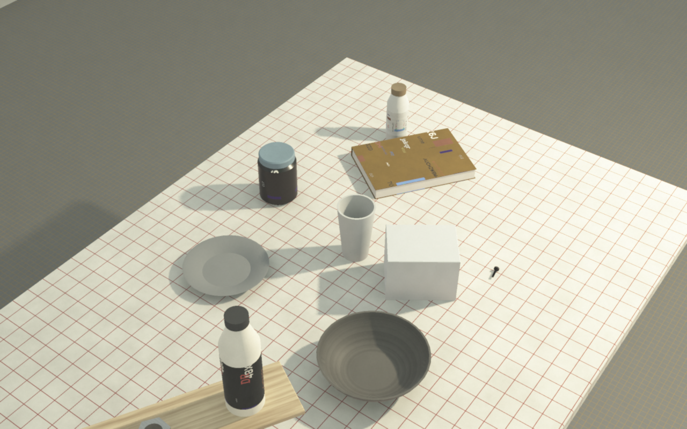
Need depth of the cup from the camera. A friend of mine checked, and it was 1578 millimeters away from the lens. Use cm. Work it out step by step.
Depth = 157.8 cm, as given
So the depth is 157.8 cm.
